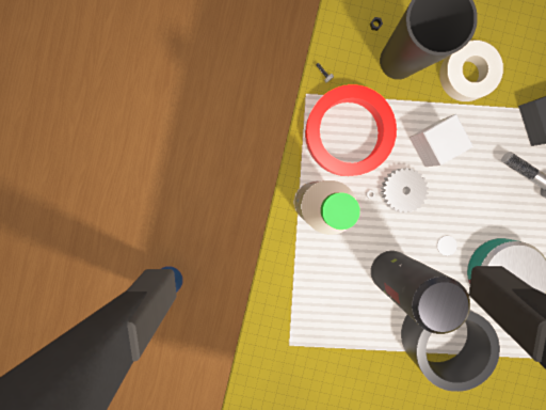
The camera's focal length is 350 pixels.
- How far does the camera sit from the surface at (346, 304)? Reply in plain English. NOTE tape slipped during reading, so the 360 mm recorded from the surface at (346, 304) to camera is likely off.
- Approximately 445 mm.
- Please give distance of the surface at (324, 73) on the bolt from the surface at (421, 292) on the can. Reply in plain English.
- Roughly 271 mm.
